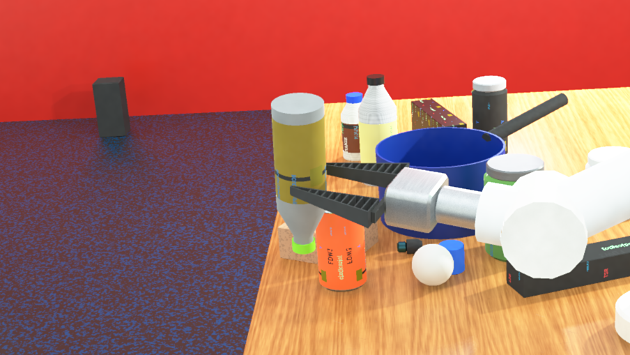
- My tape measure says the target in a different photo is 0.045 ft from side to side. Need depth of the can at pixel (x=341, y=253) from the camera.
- Approximately 4.8 ft.
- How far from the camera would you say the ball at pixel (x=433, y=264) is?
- Approximately 4.8 ft.
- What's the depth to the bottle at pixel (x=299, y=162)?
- Approximately 4.3 ft.
